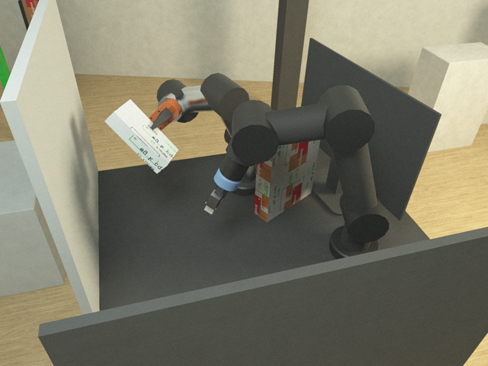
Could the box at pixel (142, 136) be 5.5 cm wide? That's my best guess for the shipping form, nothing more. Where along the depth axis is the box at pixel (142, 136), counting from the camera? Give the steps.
Actual size ≈ 7.0 cm
Endpoints: (131, 148), (150, 128)
Size in pixels = √((150 - 131)² + (148 - 128)²) = 28 px
Focal length ≈ 400 px
Depth = focal length · actual size / size in pixels = 400 · 7.0 / 28 = 100.0 cm
